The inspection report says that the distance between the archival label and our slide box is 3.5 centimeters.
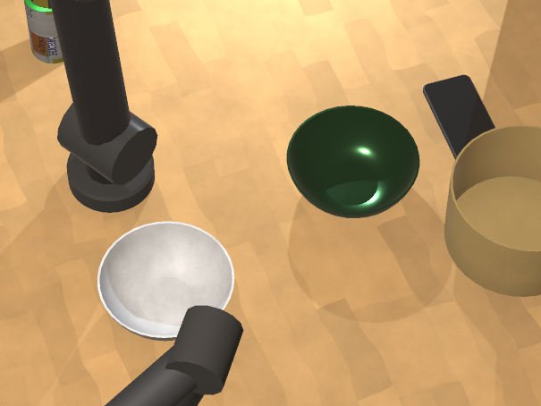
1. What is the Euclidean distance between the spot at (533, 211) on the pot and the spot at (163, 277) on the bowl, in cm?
51 cm
